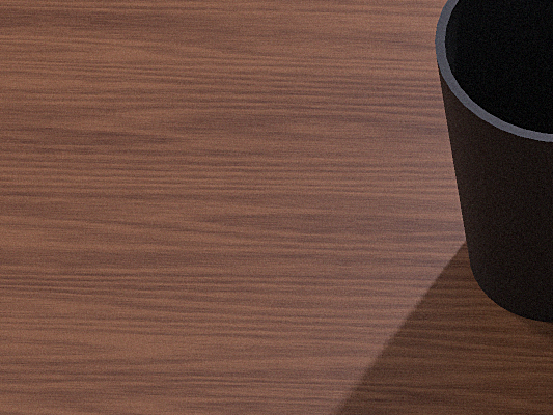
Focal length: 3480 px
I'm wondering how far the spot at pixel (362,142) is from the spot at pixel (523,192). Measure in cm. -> 12.1 cm
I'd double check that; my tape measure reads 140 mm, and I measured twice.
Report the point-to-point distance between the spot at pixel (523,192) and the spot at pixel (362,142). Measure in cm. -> 14 cm
